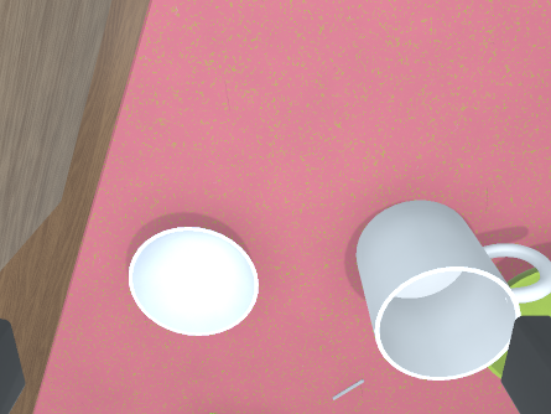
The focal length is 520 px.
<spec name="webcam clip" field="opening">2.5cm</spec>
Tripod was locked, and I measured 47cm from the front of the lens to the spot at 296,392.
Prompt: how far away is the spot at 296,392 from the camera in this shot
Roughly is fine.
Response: 47cm

